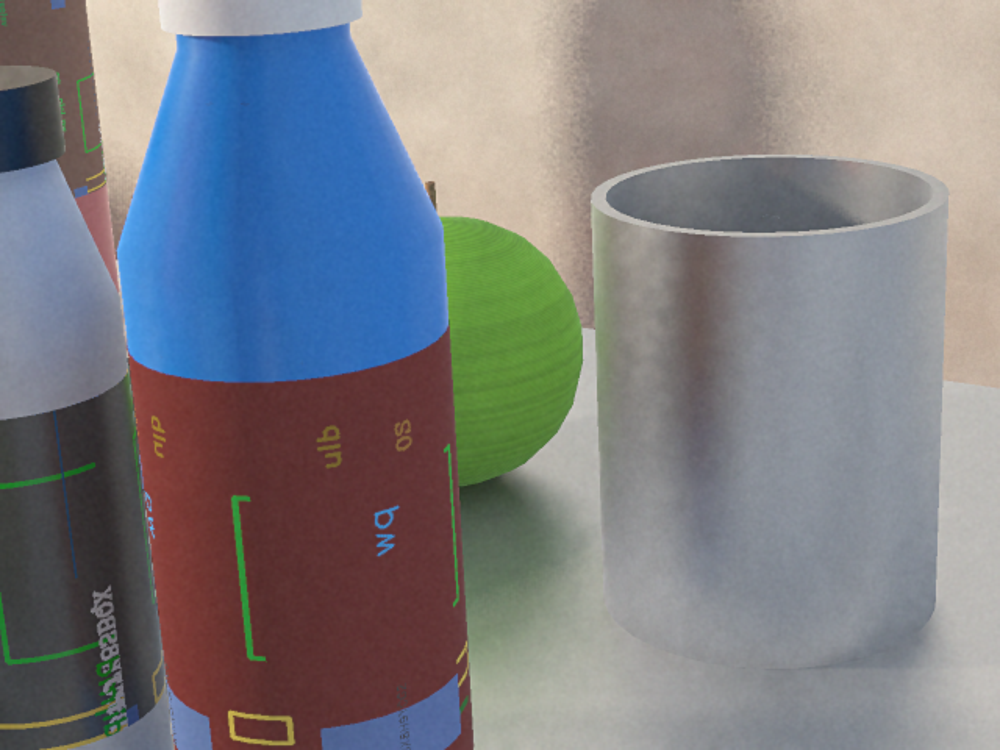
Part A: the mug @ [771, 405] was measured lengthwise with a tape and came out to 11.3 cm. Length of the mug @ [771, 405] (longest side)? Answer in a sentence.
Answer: It's 11.3 cm long.
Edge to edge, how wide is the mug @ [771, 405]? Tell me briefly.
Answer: 6.9 cm wide.
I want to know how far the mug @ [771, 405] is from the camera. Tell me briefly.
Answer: Depth: 35 cm.
